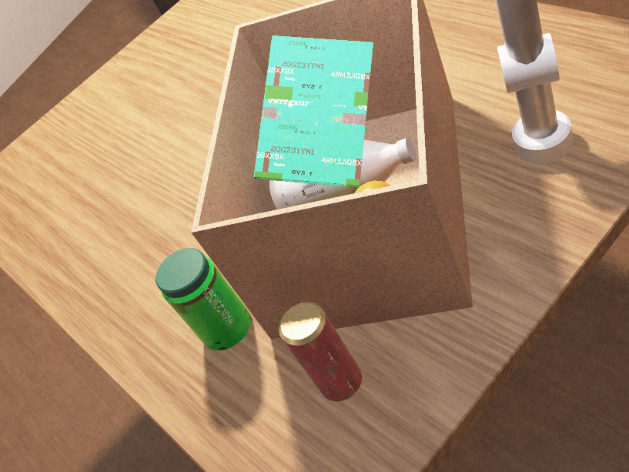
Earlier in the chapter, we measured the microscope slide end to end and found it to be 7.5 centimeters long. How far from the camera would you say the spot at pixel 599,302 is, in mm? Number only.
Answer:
1698
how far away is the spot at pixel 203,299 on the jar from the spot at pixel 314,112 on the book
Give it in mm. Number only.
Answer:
266
